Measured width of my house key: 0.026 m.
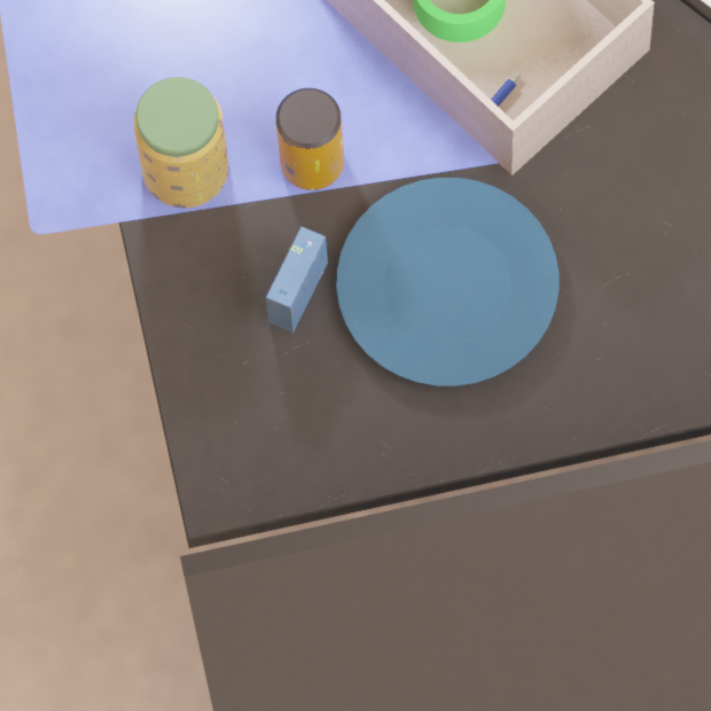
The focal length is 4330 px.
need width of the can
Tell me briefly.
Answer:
The span of the can from edge to edge is 0.06 m.
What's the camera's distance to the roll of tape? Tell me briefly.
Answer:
The camera sees the roll of tape at a depth of 4.44 m.
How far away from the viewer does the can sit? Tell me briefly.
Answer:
In camera coordinates, the can has a depth of 4.32 m.
